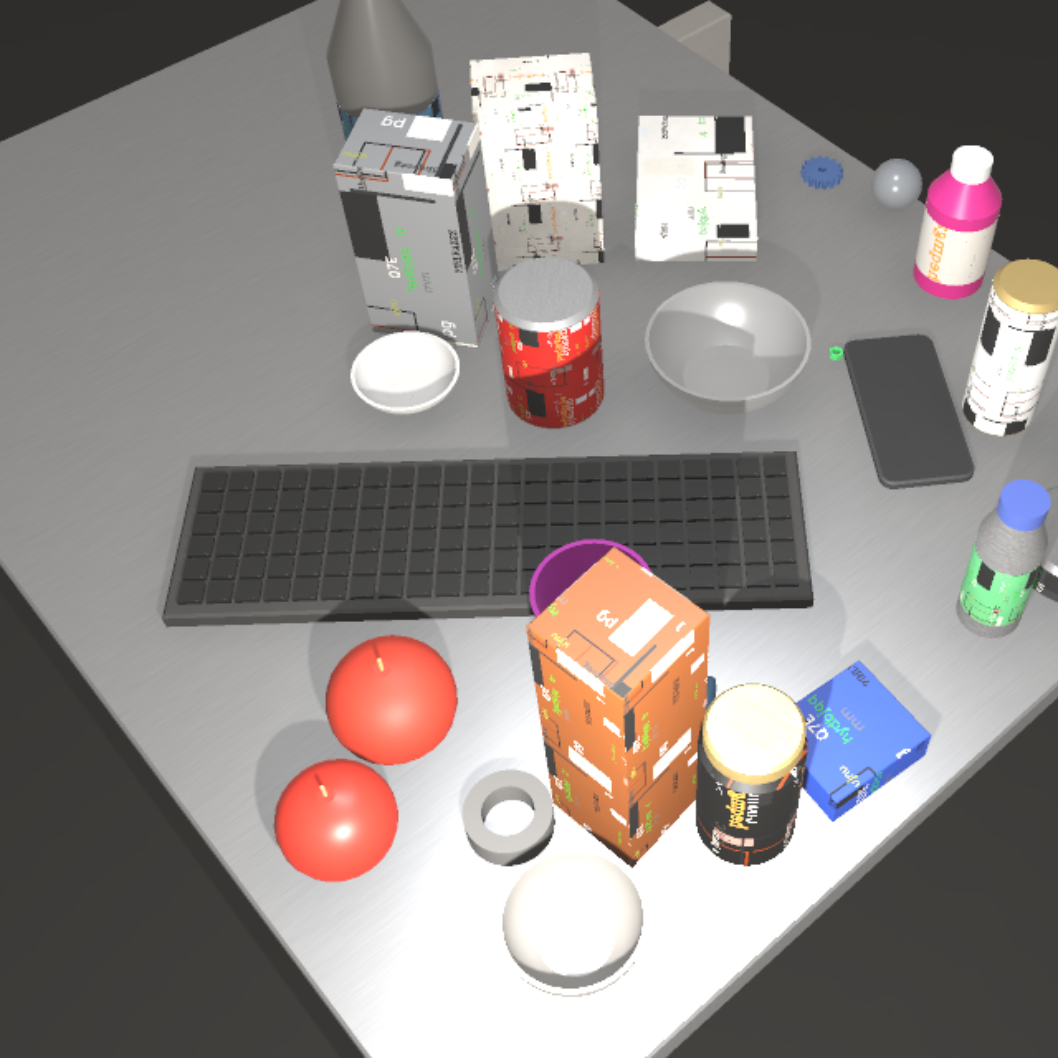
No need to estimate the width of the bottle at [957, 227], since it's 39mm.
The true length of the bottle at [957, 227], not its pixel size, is 88mm.
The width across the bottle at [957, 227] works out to 39mm.
